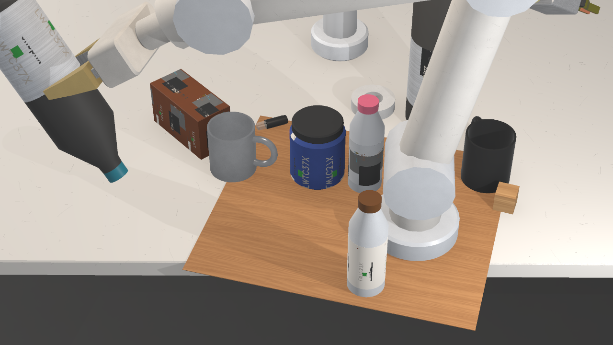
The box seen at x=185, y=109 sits 1.6 m from the camera.
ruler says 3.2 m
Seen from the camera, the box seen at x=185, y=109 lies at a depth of 3.2 m.
